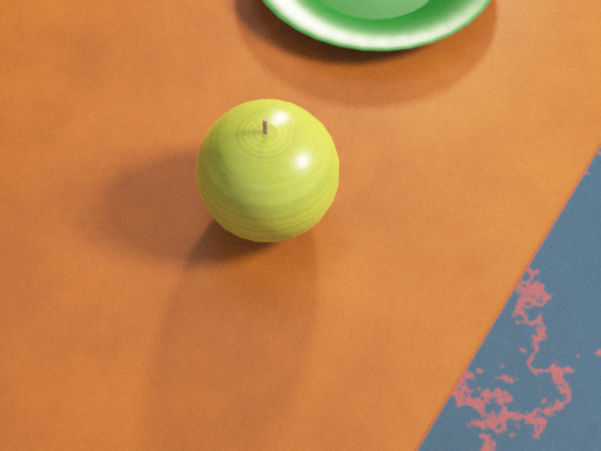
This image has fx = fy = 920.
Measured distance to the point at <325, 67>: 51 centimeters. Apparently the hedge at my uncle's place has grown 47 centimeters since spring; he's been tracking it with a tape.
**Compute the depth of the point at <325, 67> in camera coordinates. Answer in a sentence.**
The depth is 51 centimeters.

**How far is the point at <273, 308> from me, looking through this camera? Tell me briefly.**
43.5 centimeters.

